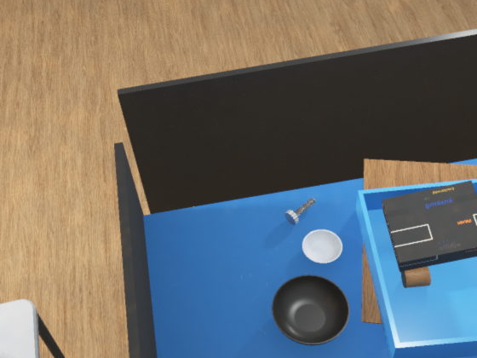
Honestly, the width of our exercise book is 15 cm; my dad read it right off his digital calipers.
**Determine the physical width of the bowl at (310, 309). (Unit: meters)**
0.17 m

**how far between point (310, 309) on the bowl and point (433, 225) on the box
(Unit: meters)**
0.33 m

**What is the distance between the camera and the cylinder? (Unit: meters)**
1.51 m

